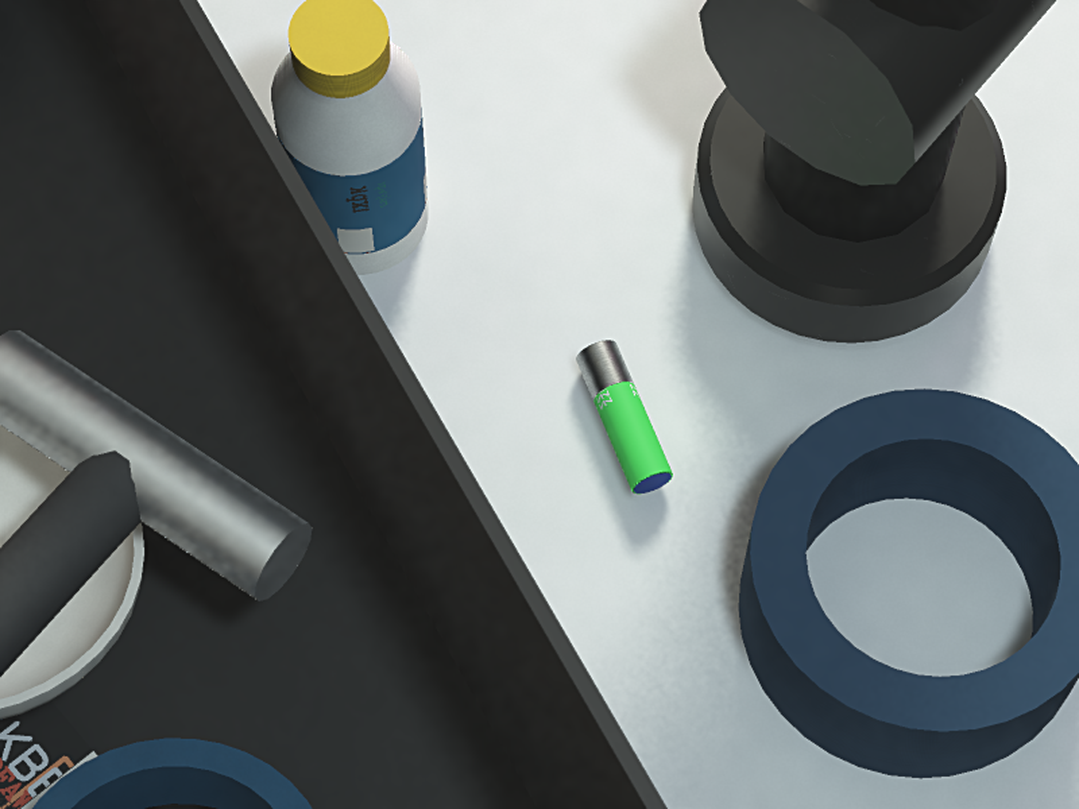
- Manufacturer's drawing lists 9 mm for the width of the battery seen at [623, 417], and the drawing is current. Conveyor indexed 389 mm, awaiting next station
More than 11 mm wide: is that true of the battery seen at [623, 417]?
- No
